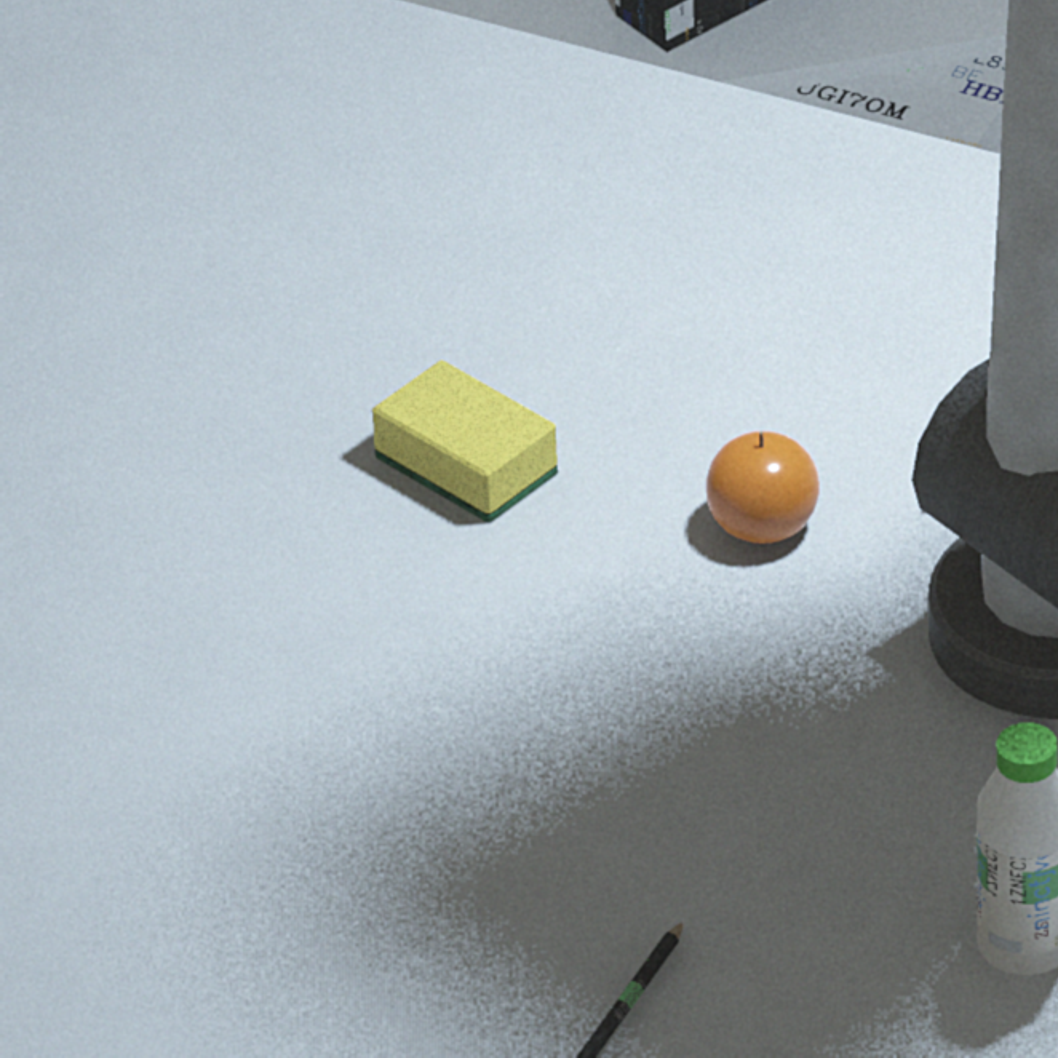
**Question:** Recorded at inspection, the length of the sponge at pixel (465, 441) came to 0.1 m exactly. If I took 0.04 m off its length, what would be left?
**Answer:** 0.06 m

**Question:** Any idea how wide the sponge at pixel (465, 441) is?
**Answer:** 0.07 m

